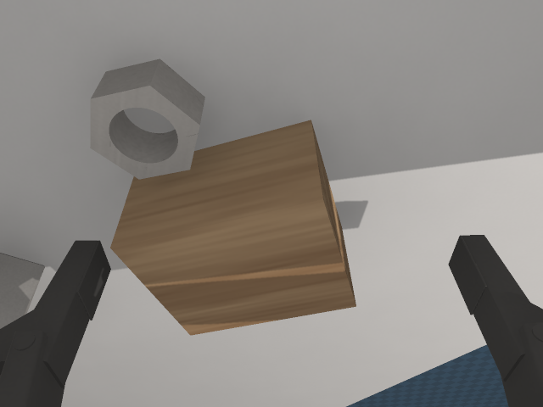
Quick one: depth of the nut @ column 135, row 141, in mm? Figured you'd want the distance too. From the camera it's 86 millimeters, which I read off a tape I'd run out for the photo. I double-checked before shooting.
86 millimetres
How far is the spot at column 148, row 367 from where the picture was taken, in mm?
Roughly 170 millimetres
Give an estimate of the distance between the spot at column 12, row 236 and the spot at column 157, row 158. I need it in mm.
Roughly 58 millimetres
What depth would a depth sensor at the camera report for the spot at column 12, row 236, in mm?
Roughly 113 millimetres
